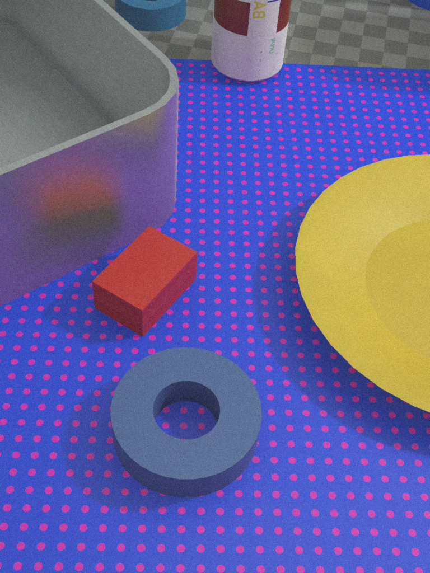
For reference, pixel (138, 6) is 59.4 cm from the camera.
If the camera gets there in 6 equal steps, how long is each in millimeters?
99 millimetres
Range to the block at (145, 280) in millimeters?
420 millimetres
